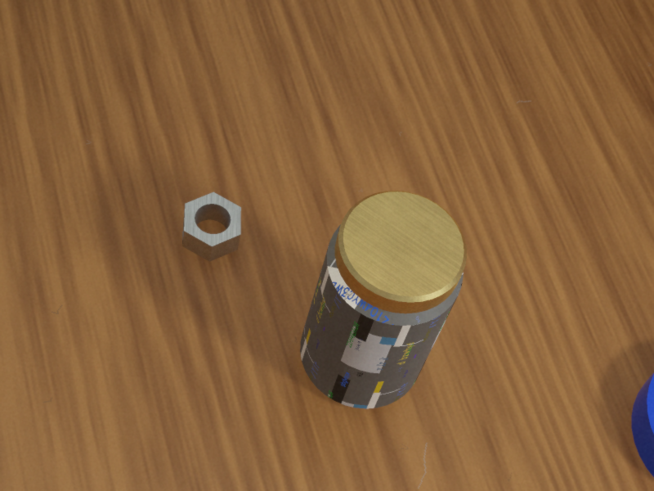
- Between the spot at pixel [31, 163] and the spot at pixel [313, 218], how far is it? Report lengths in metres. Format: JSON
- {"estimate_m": 0.169}
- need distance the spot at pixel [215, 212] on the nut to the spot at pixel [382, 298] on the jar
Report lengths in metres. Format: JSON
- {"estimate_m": 0.174}
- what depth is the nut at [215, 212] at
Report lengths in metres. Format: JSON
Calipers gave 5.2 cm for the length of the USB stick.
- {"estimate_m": 0.729}
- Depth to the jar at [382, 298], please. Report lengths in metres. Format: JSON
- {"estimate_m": 0.587}
